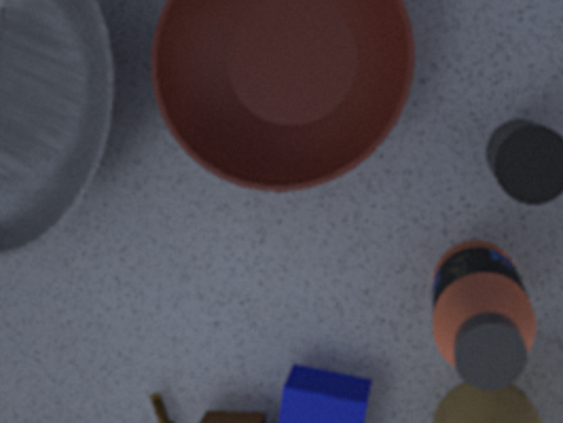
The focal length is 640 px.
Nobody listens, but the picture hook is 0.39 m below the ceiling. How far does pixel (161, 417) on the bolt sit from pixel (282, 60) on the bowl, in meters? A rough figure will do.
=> about 0.23 m
